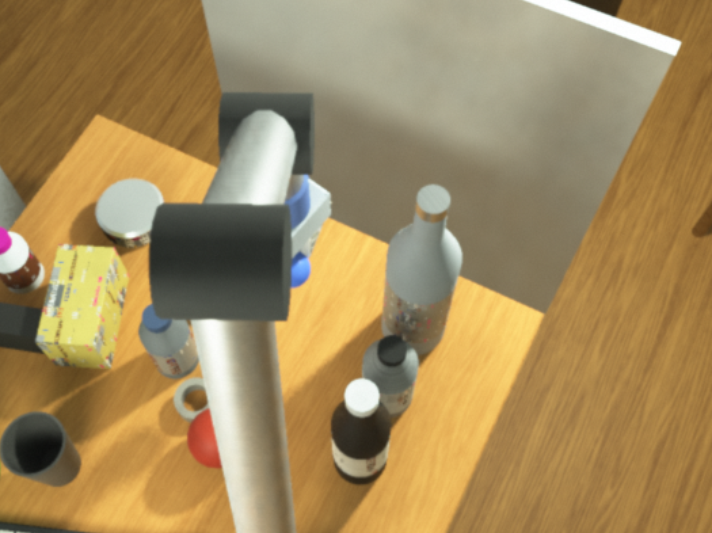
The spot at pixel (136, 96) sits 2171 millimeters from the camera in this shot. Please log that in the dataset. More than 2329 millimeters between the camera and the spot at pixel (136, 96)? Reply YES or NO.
NO
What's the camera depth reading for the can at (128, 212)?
Approx. 1103 millimeters
